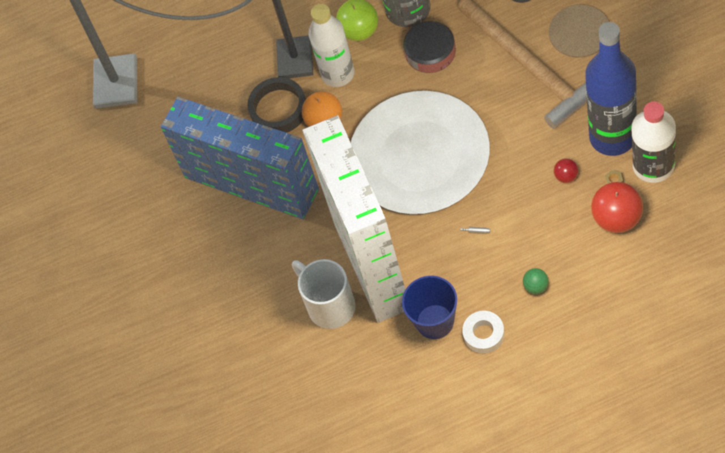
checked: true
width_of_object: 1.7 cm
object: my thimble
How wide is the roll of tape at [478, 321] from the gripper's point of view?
6 cm.
